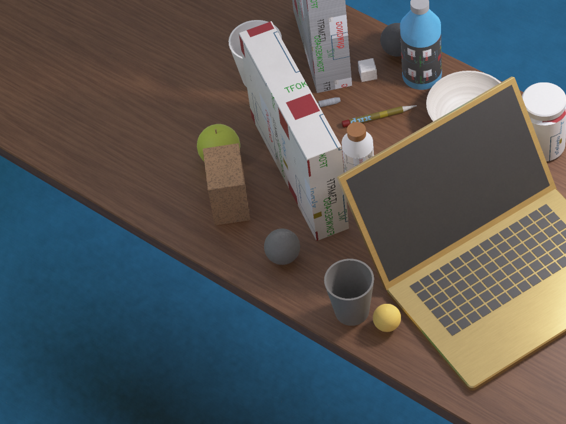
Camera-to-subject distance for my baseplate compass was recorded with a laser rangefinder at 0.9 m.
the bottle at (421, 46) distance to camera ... 3 m
